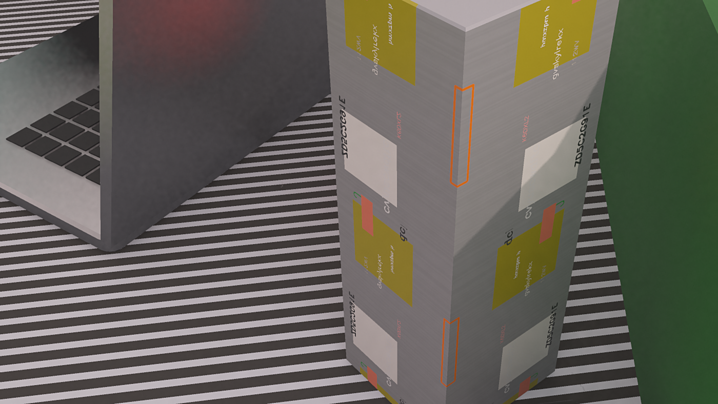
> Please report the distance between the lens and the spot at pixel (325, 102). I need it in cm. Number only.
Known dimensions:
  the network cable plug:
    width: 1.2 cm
58.8
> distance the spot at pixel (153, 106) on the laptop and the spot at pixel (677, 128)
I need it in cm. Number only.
24
